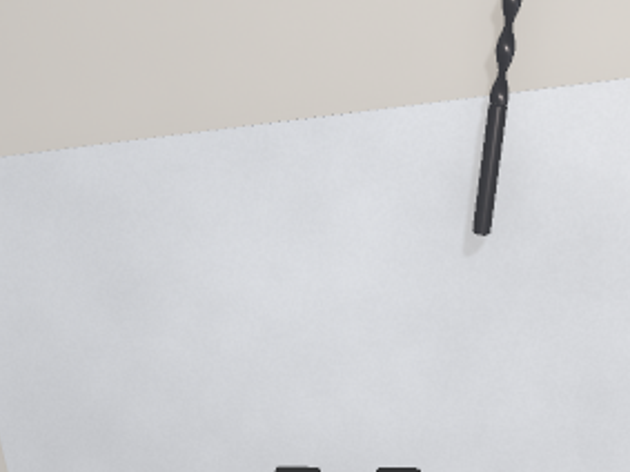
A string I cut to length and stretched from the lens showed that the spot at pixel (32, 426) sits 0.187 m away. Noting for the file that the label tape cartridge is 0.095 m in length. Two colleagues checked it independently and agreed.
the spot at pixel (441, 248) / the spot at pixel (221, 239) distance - 0.044 m
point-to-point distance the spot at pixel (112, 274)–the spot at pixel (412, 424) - 0.069 m
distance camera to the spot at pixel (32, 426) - 0.187 m
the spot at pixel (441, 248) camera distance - 0.153 m
